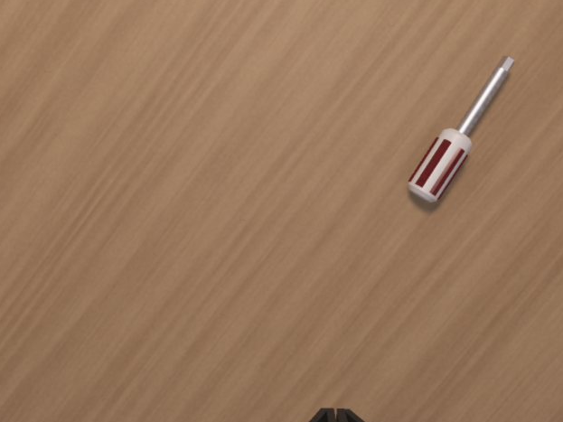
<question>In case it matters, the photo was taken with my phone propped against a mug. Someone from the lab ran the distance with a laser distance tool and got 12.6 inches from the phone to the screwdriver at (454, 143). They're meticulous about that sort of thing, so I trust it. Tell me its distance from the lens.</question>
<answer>According to the information above, 12.6 inches.</answer>
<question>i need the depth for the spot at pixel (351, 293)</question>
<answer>Depth: 14.2 inches.</answer>
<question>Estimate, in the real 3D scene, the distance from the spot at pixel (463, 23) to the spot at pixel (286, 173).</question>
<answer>I get 6.8 inches.</answer>
